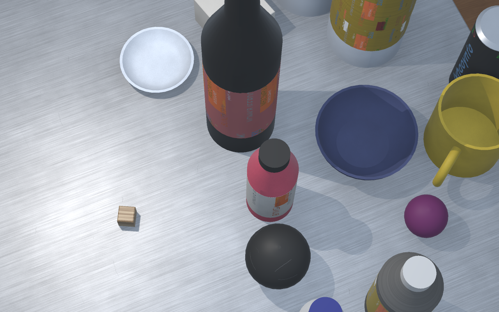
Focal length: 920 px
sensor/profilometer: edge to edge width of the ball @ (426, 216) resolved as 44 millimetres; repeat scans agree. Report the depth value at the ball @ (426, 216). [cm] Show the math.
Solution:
Real size ≈ 4.4 cm (as stated)
Edges: (404, 216), (448, 216)
Size in pixels = 448 - 404 = 44 px
Depth = focal length · real size / size in pixels = 920 · 4.4 / 44 = 92.0 cm
